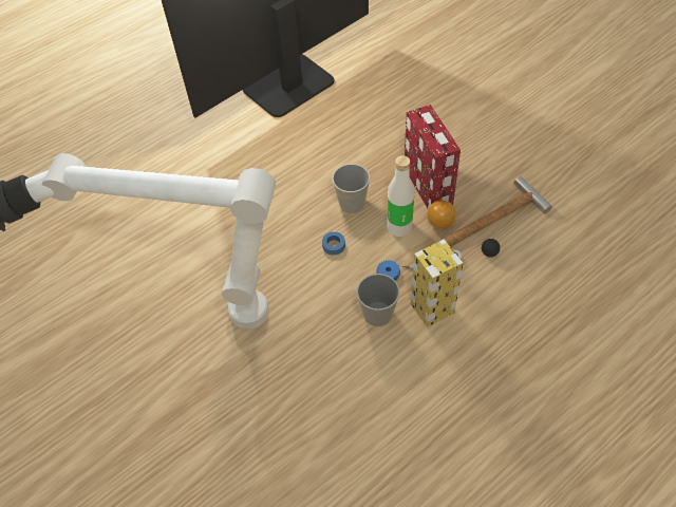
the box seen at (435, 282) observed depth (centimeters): 145
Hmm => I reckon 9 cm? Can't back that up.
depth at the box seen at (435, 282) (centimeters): 145
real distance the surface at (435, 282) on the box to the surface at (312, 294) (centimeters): 32
